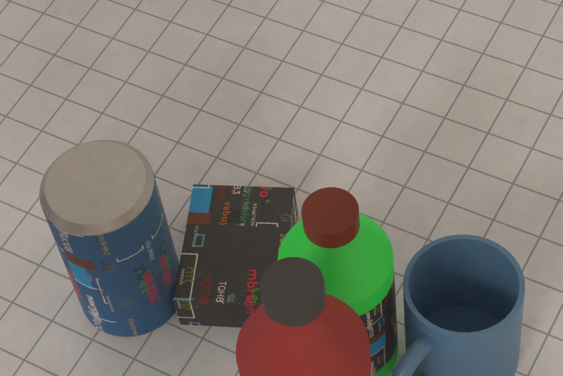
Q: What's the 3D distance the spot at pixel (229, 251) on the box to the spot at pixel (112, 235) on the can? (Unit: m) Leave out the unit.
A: 0.108
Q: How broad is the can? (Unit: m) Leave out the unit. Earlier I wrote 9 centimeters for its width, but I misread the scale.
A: 0.064
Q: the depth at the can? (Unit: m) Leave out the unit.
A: 0.776
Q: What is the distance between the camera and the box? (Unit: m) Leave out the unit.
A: 0.86
